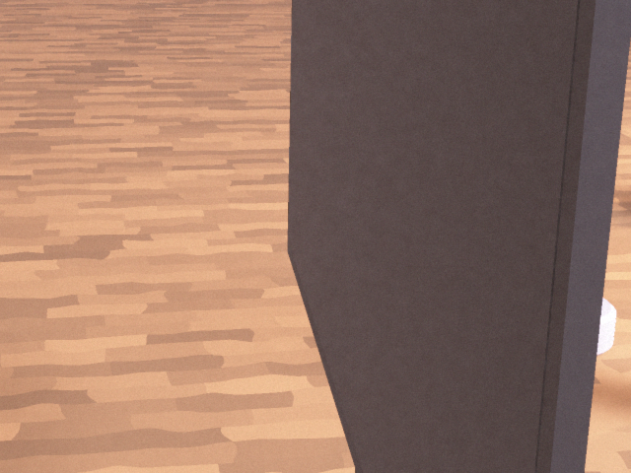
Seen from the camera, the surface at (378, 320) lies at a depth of 48 centimeters.
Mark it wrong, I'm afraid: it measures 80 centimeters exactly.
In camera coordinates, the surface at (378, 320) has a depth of 80 centimeters.
